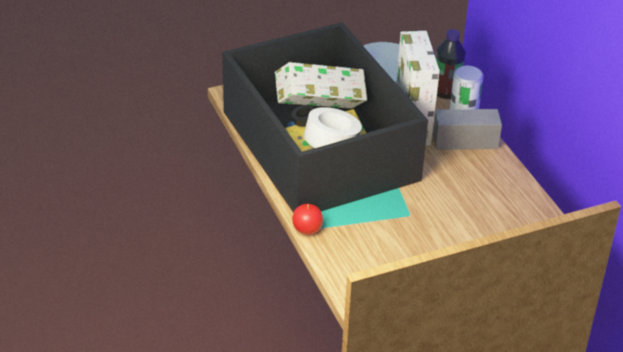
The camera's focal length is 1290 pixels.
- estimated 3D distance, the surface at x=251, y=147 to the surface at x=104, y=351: 101 cm
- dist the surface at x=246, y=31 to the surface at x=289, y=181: 219 cm
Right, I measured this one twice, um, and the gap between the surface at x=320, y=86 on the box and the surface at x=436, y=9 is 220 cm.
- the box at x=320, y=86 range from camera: 271 cm
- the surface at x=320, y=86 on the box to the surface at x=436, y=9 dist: 220 cm
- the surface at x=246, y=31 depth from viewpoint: 467 cm
